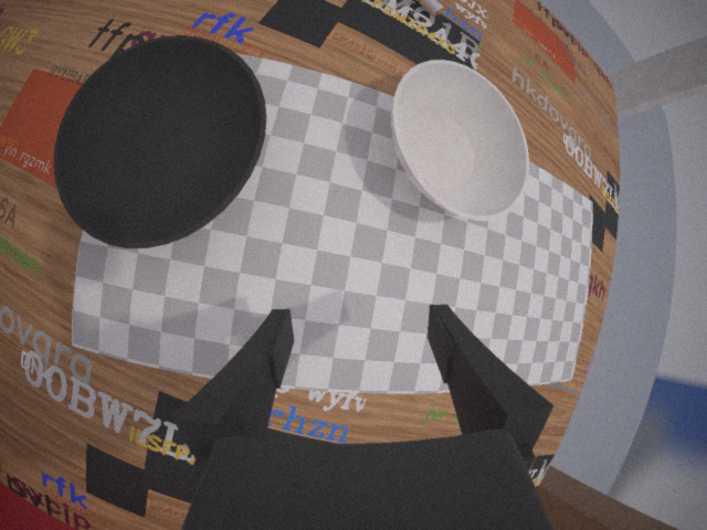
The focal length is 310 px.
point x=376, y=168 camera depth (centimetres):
19
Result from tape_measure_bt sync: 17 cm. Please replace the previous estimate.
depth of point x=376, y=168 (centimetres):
17
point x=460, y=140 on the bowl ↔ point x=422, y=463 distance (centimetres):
19
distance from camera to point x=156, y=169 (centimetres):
13
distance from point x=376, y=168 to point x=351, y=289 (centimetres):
7
